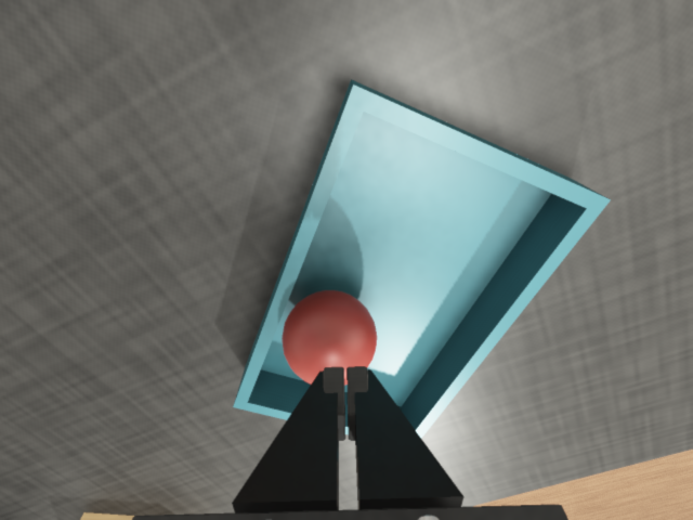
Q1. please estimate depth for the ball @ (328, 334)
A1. ~14.5 cm

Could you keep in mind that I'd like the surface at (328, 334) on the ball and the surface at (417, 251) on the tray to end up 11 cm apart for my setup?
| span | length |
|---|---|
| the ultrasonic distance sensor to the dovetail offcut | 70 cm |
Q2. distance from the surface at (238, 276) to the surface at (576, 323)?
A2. ~17.9 cm

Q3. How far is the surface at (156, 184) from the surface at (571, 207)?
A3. ~16.9 cm

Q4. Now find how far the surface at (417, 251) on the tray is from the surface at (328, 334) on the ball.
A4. ~5.7 cm

